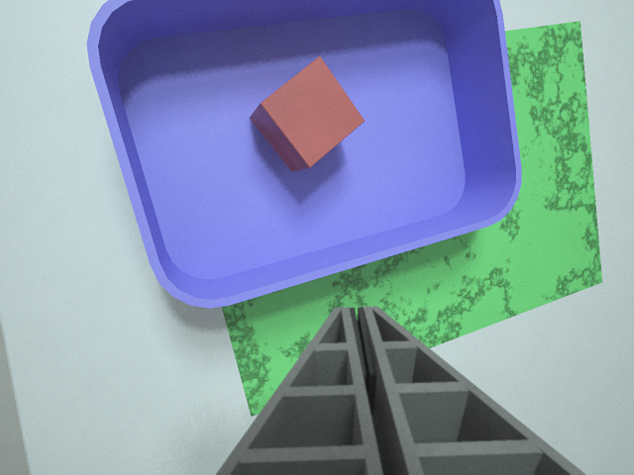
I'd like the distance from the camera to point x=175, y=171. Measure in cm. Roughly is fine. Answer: about 27 centimeters
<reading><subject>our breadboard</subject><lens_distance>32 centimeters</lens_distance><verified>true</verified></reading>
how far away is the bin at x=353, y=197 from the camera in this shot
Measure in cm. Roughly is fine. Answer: about 31 centimeters
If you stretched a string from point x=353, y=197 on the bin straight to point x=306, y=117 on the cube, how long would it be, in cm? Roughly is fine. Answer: about 9 centimeters
